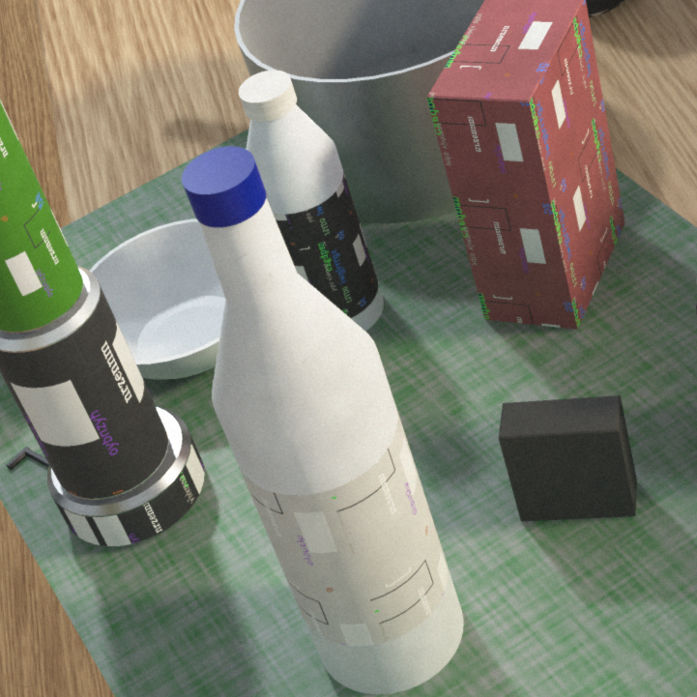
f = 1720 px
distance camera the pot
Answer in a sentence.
The range from the camera to the pot is 48.6 in.
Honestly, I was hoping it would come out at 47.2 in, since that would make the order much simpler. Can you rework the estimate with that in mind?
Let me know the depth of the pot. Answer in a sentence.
The depth of the pot is 48.6 in.
